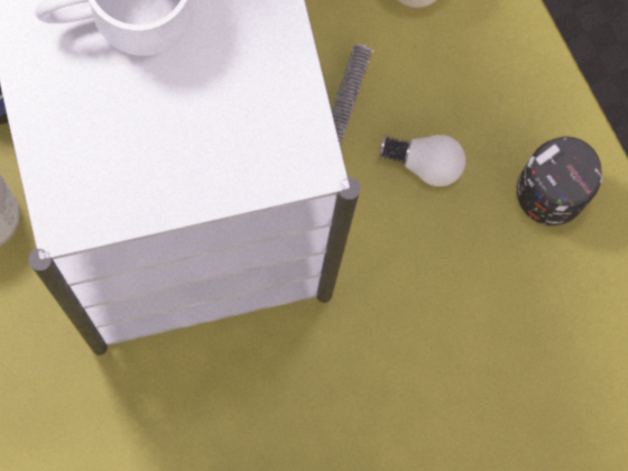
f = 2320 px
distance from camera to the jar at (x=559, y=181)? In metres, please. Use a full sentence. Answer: The scene depth at the jar at (x=559, y=181) is 2.06 metres.
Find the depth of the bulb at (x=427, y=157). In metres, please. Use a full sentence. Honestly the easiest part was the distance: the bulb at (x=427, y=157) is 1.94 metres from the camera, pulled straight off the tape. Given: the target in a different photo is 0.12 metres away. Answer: The bulb at (x=427, y=157) has a depth from the camera of 1.94 metres.
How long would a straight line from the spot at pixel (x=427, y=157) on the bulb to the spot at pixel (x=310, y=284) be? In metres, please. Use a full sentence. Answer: The straight-line distance between the spot at pixel (x=427, y=157) on the bulb and the spot at pixel (x=310, y=284) is 0.15 metres.
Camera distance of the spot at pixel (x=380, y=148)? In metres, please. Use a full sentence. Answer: In camera coordinates, the spot at pixel (x=380, y=148) has a depth of 1.98 metres.
